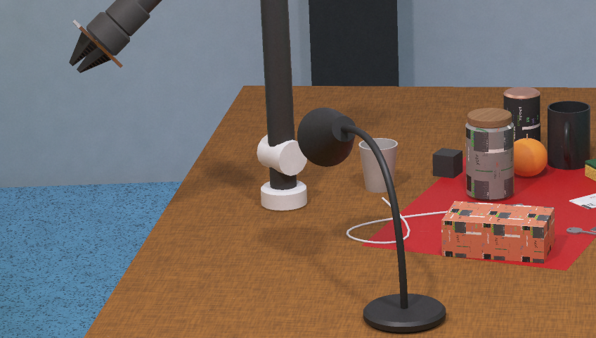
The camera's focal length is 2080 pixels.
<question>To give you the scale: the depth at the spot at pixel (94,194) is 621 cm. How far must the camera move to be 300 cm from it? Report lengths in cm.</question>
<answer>That comes to 321 cm.</answer>
